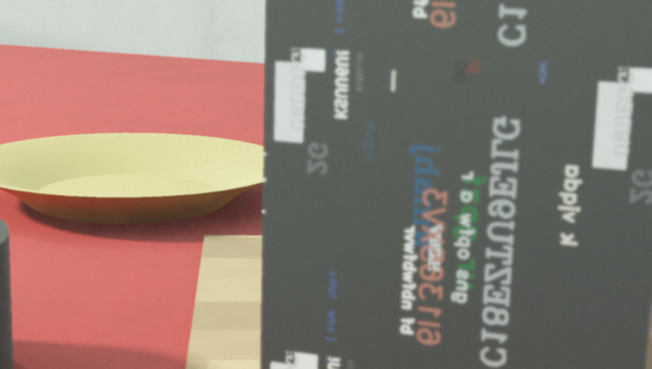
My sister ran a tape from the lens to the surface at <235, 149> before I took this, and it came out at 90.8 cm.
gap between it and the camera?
90.8 cm

